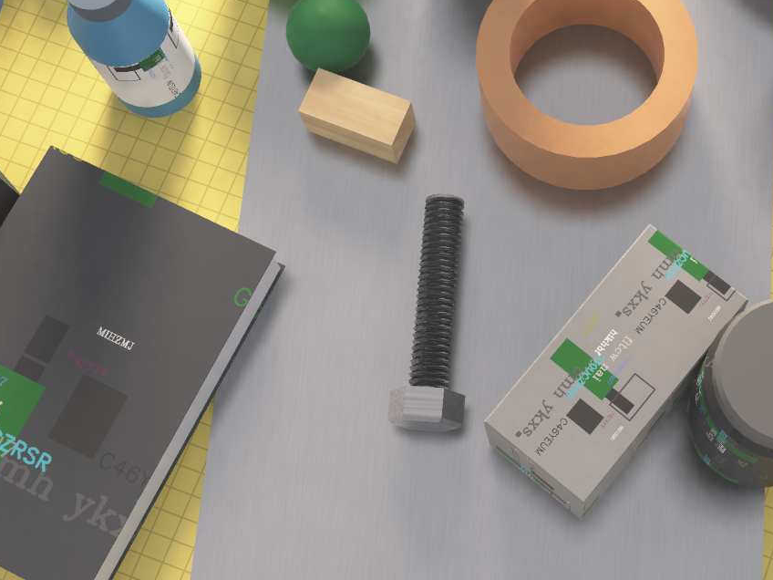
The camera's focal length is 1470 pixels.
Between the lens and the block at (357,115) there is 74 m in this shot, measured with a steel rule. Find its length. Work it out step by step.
74 m can't be right, so I'll go by the picture.
Depth ≈ 74.0 cm
Edge pixels: (305, 96), (410, 135)
Apparent span = √((410 − 305)² + (135 − 96)²) = 112 px
True span = depth × apparent span / focal length = 74.0 × 112 / 1470 = 5.6 cm
